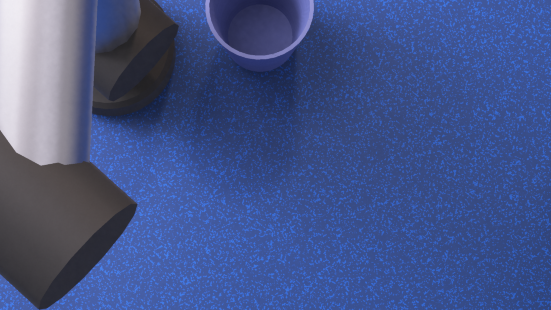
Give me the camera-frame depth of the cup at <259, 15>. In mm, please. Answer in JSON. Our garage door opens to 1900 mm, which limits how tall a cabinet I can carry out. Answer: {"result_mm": 1639}
